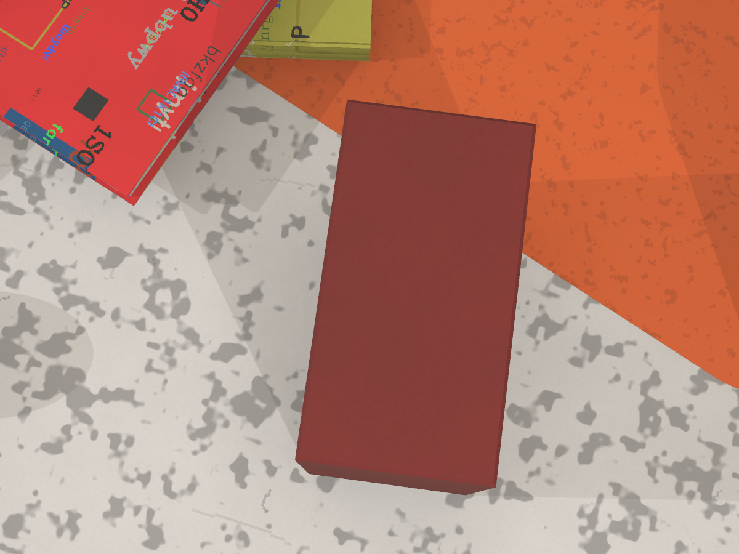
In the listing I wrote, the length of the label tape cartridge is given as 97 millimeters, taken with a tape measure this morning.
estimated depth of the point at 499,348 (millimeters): 255
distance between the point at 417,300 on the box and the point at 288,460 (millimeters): 86
